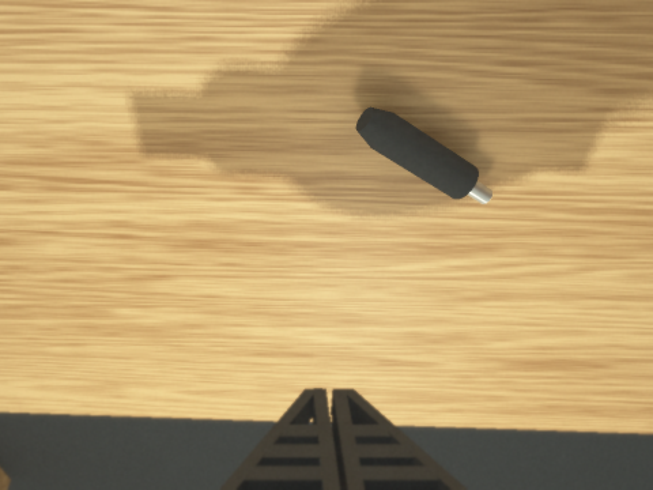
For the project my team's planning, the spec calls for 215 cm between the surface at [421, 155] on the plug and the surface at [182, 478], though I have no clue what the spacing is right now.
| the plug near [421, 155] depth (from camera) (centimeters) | 18 |
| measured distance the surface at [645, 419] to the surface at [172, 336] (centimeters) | 25 |
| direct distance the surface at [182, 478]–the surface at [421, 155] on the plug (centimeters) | 225 |
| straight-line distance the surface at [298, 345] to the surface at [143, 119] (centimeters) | 13 |
